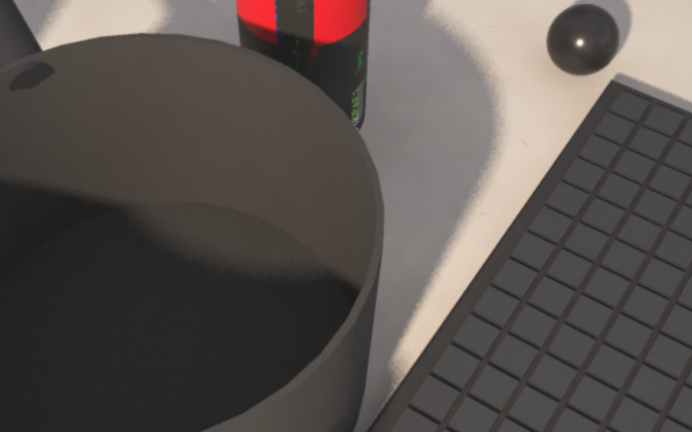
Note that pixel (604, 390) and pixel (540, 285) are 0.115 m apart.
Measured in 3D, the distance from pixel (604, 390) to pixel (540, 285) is 0.115 m.
